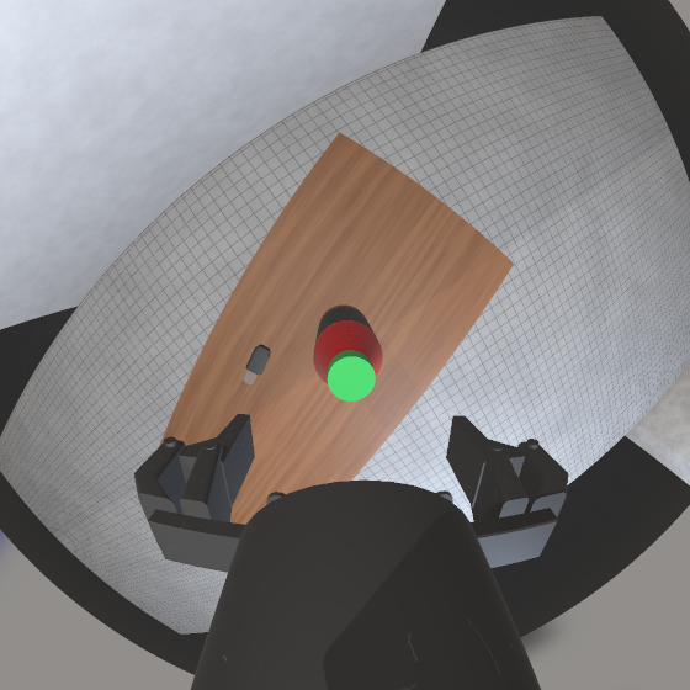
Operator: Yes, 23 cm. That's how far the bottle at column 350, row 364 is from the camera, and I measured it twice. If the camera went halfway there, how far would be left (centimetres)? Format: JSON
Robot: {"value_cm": 11.5}
